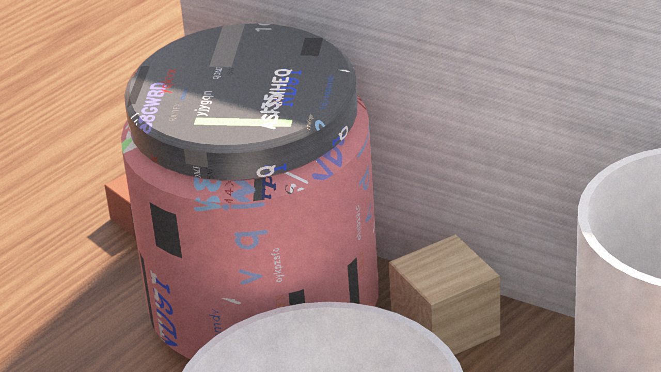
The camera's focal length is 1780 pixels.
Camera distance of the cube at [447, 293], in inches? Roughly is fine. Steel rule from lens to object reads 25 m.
Roughly 25 in. The 25 m figure must have the wrong number or unit.
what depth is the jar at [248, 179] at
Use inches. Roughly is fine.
That's 24 in.
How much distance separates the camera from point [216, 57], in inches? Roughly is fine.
Approximately 25 in.
